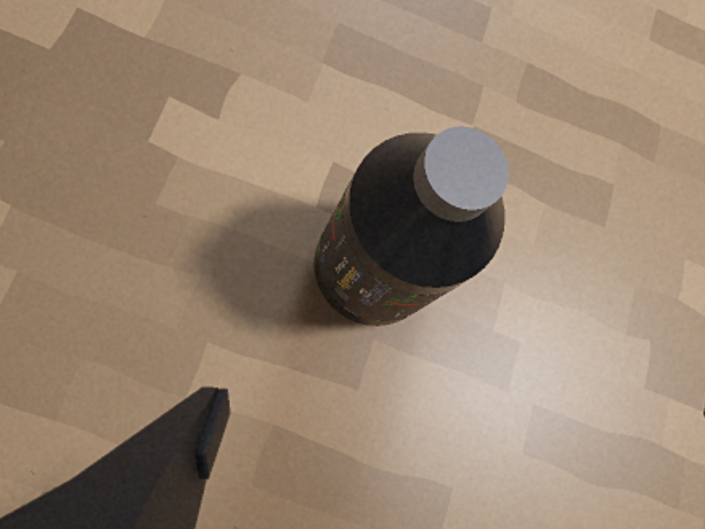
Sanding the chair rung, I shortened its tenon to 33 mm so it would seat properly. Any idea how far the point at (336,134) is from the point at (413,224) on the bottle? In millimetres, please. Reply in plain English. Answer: About 144 mm, straight-line.
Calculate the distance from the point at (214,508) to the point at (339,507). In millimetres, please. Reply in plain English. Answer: It comes to 58 mm.
